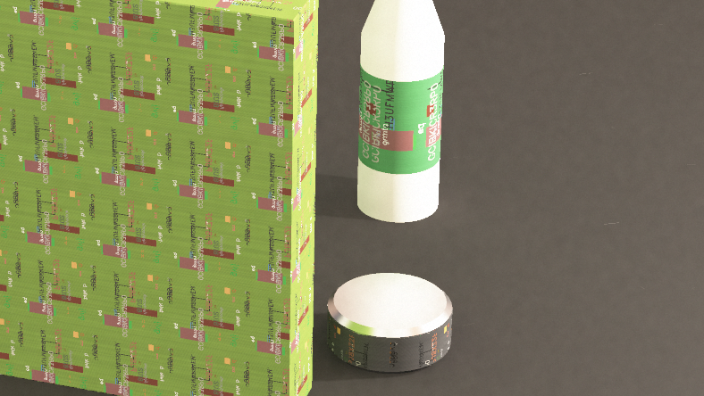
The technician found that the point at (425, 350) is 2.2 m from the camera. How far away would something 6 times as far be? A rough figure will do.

13.2 m

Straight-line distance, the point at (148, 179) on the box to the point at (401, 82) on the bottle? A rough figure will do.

0.3 m

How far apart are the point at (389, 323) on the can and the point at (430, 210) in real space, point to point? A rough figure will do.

0.2 m

